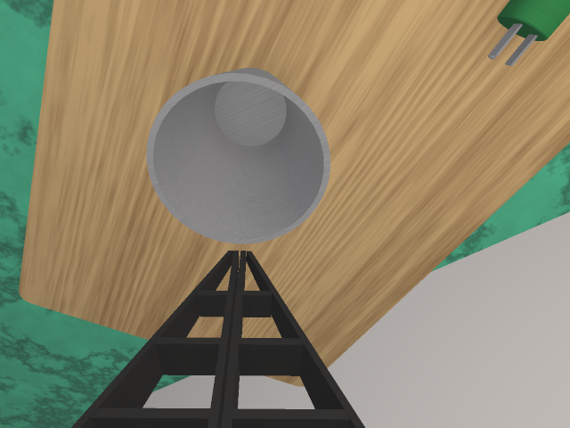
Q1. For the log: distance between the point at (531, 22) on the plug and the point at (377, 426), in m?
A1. 0.551 meters

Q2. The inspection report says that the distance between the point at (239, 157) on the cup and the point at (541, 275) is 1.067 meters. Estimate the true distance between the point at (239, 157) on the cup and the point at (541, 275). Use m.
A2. 1.067 meters

